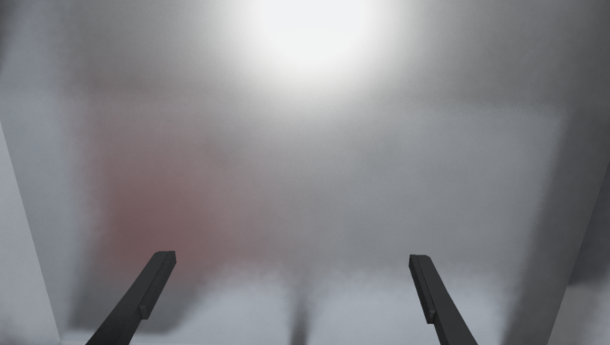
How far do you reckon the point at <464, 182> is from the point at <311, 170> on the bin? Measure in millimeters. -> 65 millimeters
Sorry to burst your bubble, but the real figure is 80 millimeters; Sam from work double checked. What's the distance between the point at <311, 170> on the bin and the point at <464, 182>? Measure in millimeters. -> 80 millimeters
